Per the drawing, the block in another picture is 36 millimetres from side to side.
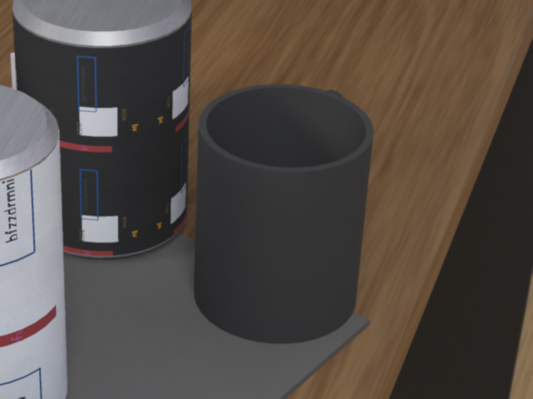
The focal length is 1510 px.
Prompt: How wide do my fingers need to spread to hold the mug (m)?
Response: 0.067 metres.

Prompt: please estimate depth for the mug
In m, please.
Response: 0.577 metres.

